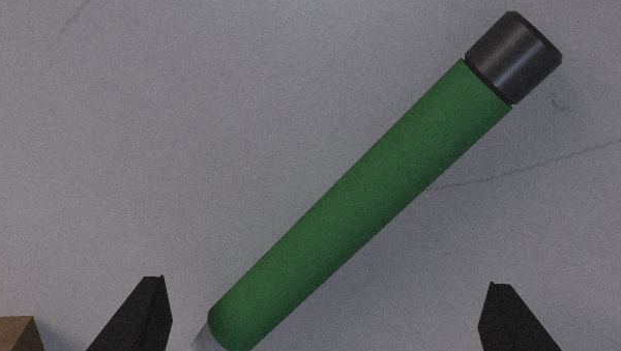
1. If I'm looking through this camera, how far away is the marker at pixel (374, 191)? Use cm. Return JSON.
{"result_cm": 10.8}
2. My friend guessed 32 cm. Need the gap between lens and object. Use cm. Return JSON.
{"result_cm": 10.8}
